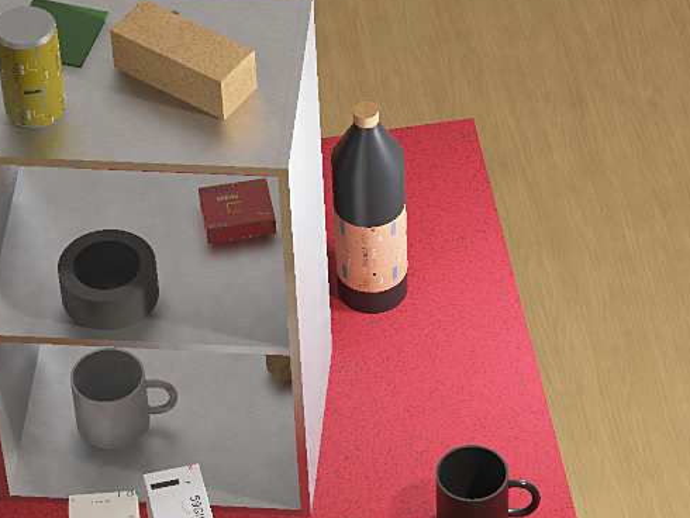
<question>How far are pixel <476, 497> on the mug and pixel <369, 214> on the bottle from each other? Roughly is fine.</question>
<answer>About 0.4 m.</answer>
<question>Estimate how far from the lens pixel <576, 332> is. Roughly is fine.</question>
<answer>Its depth is about 5.1 m.</answer>
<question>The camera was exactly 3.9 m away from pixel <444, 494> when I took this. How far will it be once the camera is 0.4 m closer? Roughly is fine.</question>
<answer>That would be 3.5 m.</answer>
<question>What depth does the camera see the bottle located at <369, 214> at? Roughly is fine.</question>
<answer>The camera is 4.1 m from the bottle located at <369, 214>.</answer>
